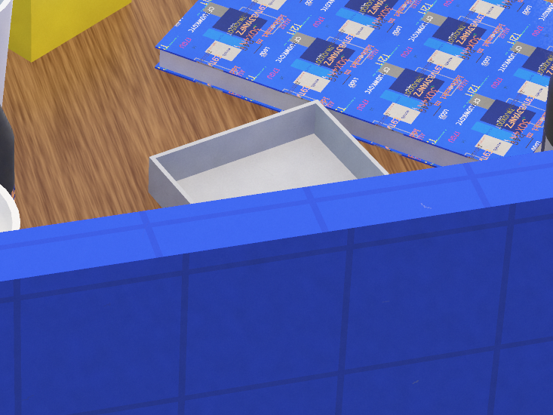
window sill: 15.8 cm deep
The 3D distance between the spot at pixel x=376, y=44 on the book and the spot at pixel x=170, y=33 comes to 10.8 cm.
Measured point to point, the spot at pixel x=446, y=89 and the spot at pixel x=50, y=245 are 85.1 cm apart.
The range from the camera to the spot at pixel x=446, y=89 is 177.1 cm.
